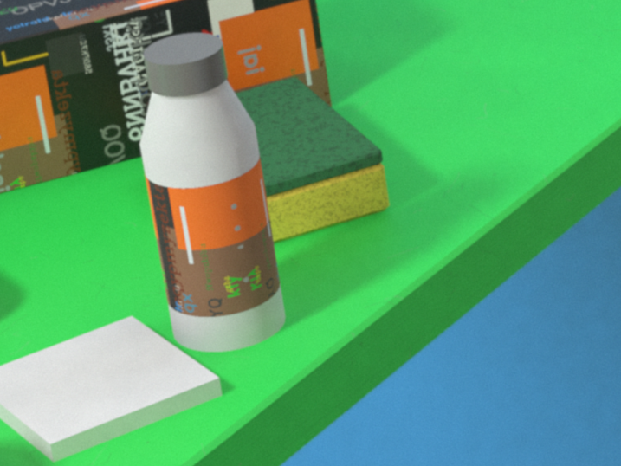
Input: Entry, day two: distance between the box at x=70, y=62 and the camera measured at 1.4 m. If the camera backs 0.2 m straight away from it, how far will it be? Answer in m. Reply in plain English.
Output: It works out to 1.6 m.
